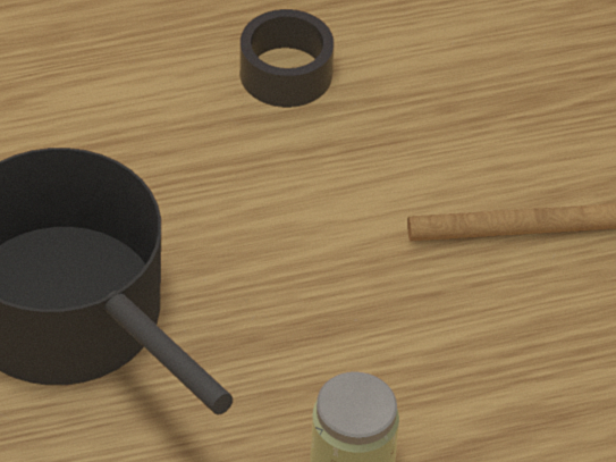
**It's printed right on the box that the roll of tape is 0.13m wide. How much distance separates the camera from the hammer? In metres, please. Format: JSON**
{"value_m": 3.03}

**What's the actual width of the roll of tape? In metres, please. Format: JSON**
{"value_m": 0.13}

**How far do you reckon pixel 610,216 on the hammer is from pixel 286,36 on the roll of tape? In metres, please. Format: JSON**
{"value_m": 0.54}

